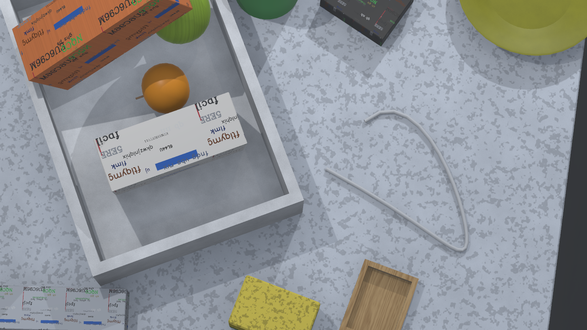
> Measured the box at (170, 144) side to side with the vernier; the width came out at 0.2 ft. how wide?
0.2 ft
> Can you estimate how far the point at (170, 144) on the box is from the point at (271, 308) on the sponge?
About 0.6 ft
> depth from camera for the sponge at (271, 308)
About 4.5 ft
